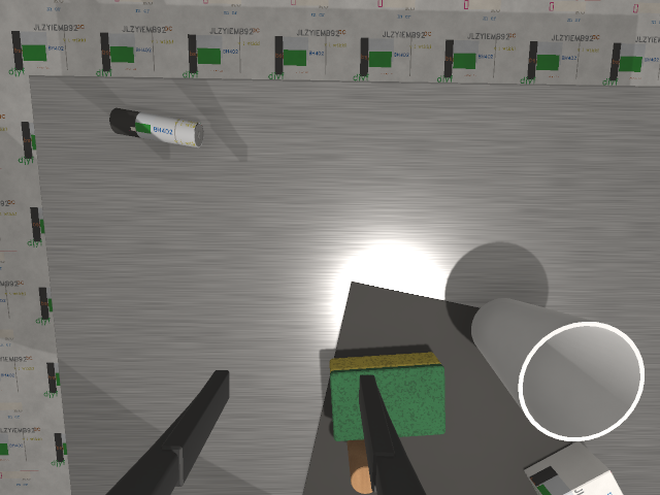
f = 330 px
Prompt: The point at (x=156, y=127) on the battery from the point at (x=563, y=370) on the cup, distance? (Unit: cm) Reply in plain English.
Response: Roughly 39.4 centimetres.

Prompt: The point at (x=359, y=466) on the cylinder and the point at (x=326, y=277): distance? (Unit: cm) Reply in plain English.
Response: Around 16.1 centimetres, point to point.

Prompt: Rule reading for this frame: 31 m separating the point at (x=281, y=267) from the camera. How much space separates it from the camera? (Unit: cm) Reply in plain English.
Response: About 30.8 centimetres, going by the photo. Is 31 m a typo?

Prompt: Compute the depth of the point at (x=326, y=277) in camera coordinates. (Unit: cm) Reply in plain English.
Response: It's roughly 31 centimetres from the lens.

